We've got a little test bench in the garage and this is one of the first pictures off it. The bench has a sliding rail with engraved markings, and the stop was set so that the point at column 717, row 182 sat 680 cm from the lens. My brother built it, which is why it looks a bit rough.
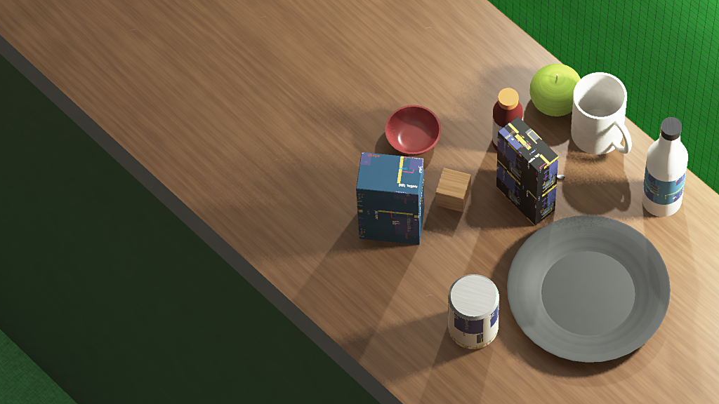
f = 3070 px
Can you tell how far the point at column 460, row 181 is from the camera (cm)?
580cm
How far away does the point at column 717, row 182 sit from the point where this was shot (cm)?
680cm
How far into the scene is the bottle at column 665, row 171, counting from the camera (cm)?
565cm
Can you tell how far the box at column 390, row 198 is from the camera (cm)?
564cm
